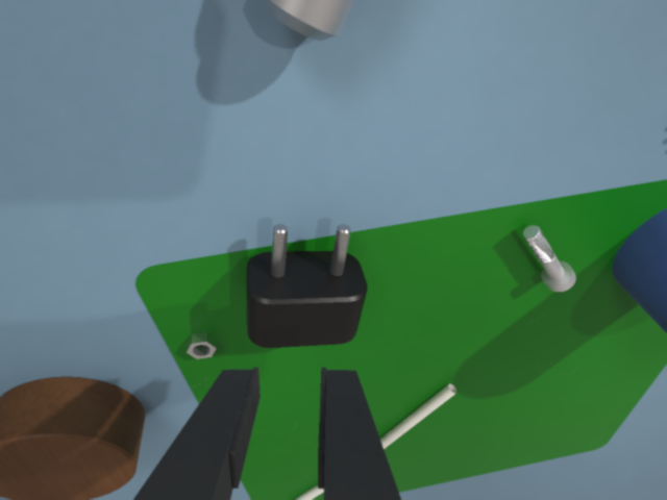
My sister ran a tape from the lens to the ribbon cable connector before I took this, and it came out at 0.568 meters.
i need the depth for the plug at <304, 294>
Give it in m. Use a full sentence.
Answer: The camera sees the plug at <304, 294> at a depth of 0.132 meters.
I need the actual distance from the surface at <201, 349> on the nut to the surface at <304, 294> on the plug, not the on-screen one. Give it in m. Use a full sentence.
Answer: The direct distance between the surface at <201, 349> on the nut and the surface at <304, 294> on the plug works out to 0.063 meters.
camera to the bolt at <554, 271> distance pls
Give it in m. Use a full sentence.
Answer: The z-distance from the camera to the bolt at <554, 271> is 0.165 meters.
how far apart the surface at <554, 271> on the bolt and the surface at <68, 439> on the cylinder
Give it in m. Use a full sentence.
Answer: The straight-line distance between the surface at <554, 271> on the bolt and the surface at <68, 439> on the cylinder is 0.189 meters.
